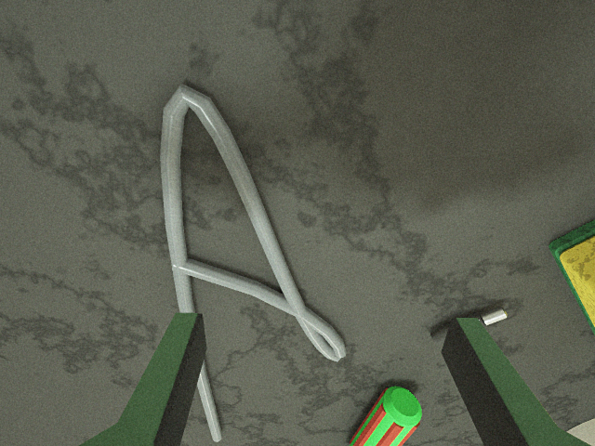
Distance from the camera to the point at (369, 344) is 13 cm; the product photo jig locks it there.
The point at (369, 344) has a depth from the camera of 13 cm.
